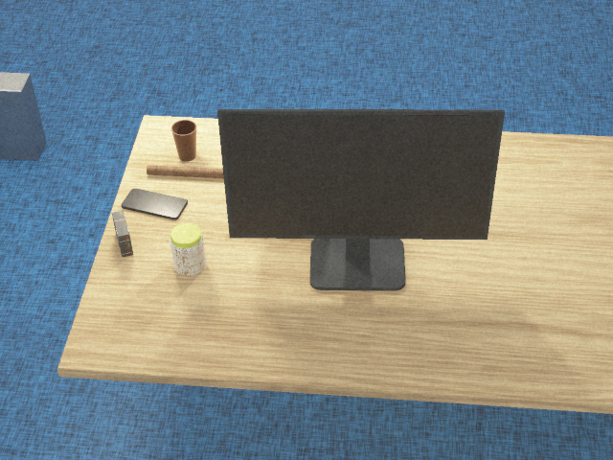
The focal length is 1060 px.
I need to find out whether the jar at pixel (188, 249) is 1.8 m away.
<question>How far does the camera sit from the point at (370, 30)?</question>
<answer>About 4.58 m.</answer>
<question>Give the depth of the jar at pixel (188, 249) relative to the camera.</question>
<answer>About 2.4 m.</answer>
